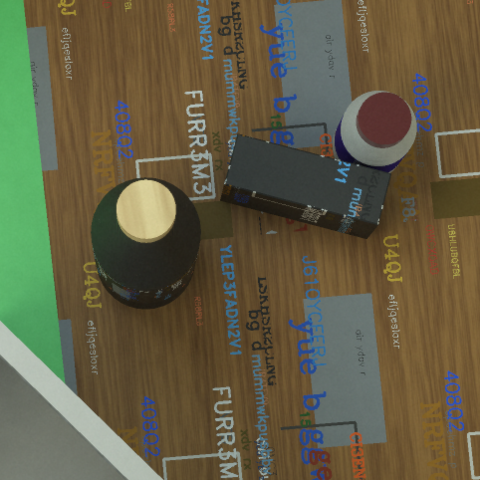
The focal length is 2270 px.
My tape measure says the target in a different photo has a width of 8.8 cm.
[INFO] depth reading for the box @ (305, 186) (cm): 130.4
